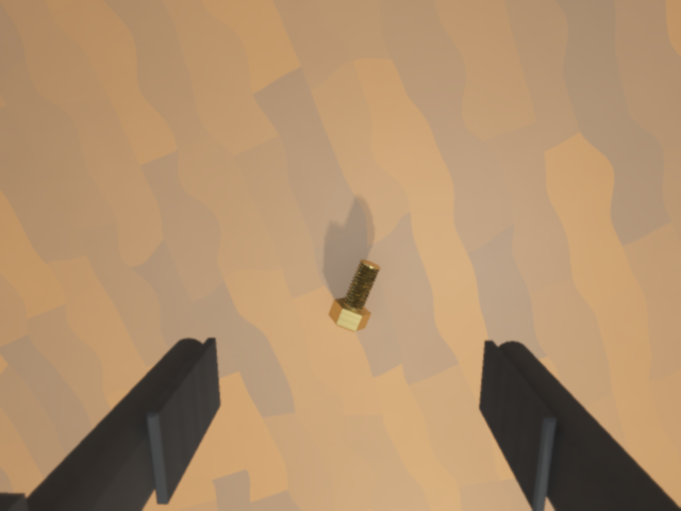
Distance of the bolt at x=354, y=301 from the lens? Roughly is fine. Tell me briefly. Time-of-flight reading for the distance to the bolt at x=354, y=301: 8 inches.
Along the camera's viewing axis, the bolt at x=354, y=301 is 8 inches out.

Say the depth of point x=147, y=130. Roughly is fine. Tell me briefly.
The range from the camera to point x=147, y=130 is 8 inches.

